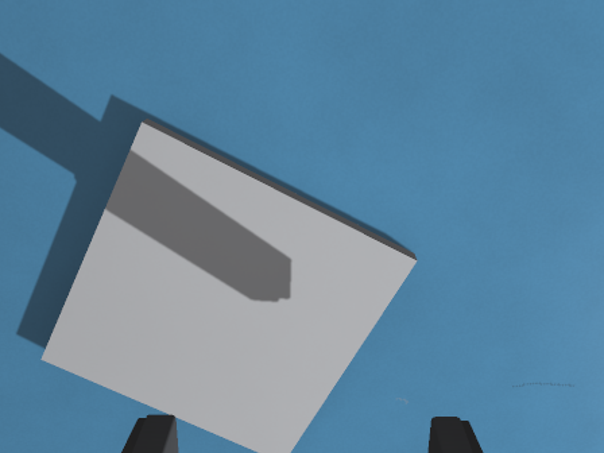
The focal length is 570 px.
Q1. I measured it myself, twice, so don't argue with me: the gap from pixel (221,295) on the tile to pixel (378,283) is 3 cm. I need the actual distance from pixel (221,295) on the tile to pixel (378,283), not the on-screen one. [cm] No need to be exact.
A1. 3 cm

